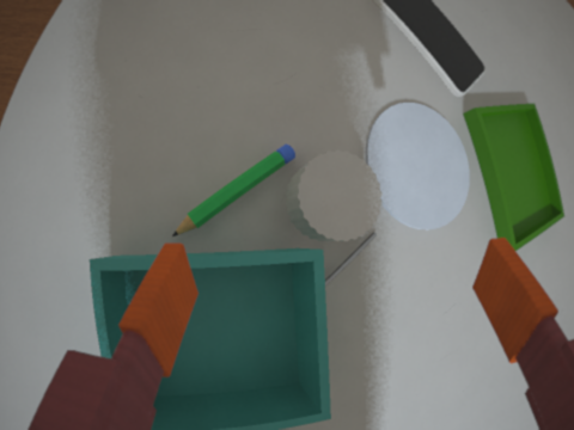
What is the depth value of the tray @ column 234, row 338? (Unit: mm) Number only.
179
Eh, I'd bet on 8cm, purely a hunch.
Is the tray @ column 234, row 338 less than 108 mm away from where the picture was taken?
No.
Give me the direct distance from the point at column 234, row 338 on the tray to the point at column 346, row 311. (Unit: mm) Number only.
74
